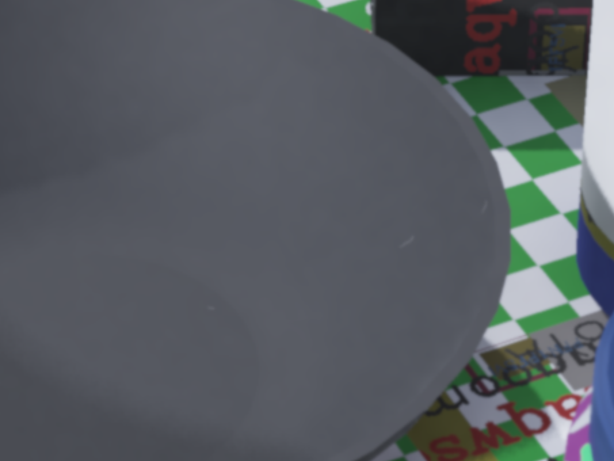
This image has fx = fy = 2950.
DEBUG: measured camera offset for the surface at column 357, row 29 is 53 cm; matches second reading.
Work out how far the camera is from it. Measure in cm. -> 53 cm
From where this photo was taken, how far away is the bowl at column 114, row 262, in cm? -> approx. 53.3 cm
